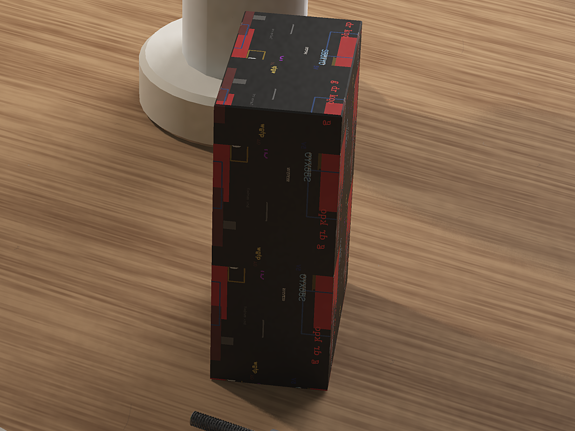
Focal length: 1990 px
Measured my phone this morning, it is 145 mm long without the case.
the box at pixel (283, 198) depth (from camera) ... 961 mm
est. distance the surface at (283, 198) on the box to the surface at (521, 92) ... 379 mm
